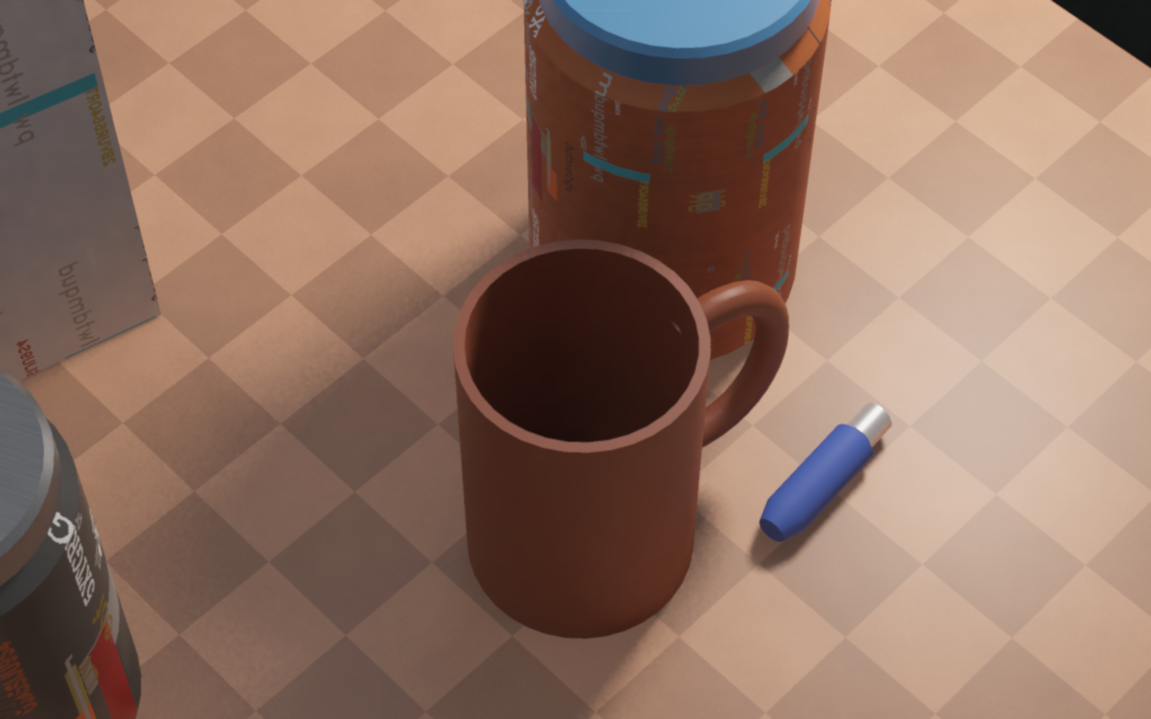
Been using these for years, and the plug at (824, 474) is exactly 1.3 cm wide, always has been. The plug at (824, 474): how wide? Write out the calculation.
Actual size ≈ 1.3 cm (given)
There's nothing to calculate: the width is 1.3 cm.
